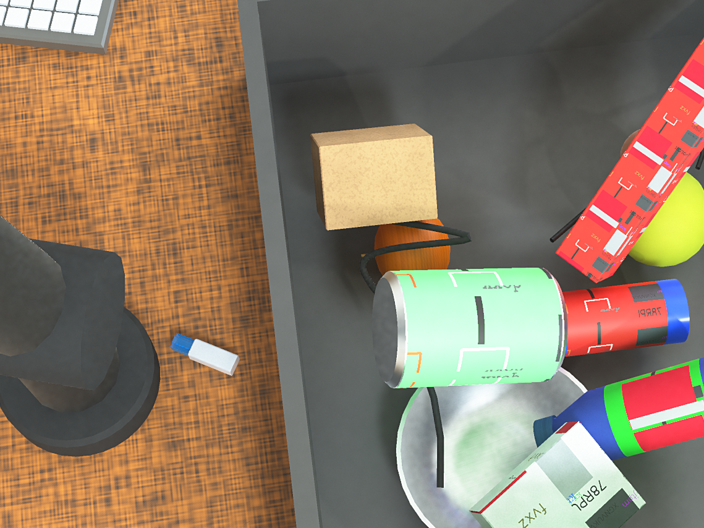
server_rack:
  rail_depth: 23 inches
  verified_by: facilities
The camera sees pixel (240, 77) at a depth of 39.9 inches.
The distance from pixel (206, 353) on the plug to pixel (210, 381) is 0.8 inches.
